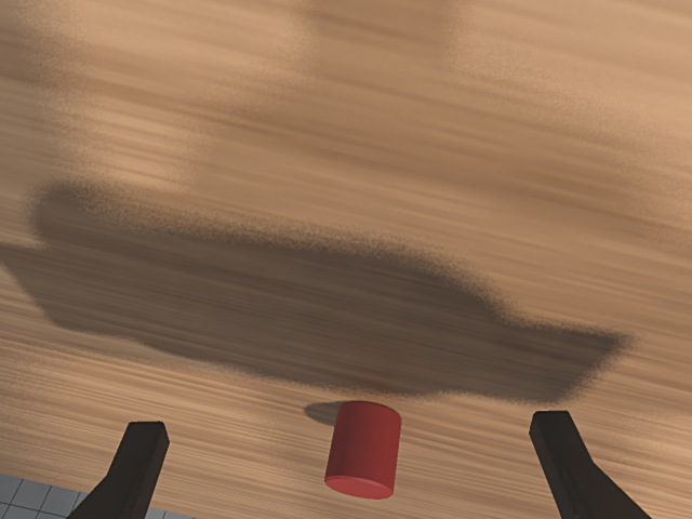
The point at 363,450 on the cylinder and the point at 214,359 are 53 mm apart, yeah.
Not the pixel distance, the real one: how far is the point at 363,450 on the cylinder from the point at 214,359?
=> 53 mm
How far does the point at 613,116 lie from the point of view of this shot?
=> 71 mm
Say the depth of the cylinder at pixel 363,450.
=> 157 mm
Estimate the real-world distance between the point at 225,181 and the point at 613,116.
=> 63 mm
